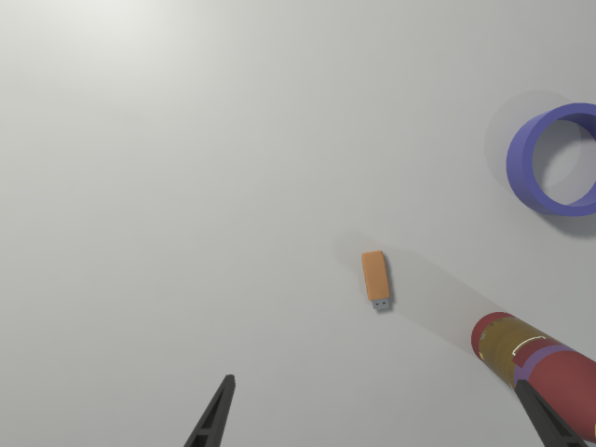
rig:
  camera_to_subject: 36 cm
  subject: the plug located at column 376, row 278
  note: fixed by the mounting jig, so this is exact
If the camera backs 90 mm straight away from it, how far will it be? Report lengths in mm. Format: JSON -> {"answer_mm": 450}
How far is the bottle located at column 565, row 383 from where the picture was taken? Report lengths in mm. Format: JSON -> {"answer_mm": 244}
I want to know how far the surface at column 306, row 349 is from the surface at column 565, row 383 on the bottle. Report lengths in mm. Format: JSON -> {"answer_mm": 226}
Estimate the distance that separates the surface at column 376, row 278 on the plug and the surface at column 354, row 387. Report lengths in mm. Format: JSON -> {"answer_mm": 123}
